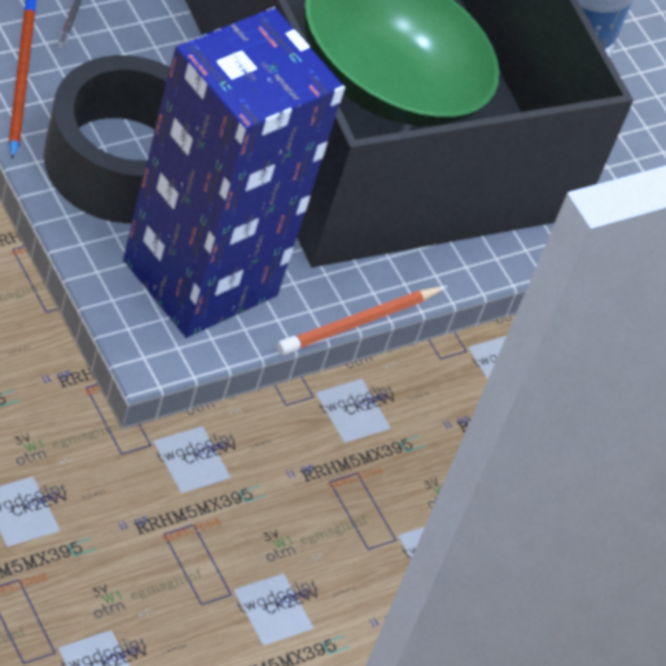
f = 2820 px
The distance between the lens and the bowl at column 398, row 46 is 6.3 ft.
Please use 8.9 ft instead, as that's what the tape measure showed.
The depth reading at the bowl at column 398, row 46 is 8.9 ft.
